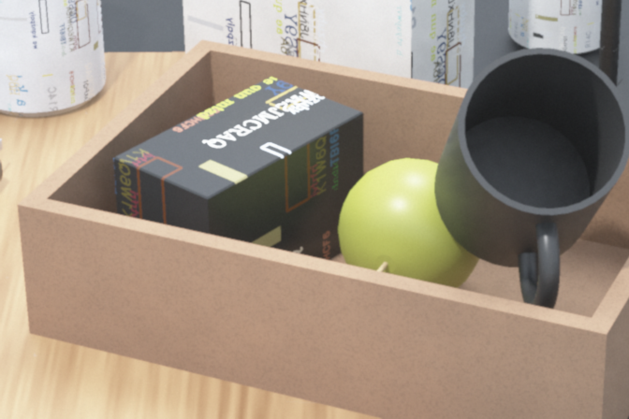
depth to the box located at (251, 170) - 110 cm
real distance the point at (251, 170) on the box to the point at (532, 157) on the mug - 13.9 cm
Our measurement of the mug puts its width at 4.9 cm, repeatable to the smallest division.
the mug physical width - 4.9 cm
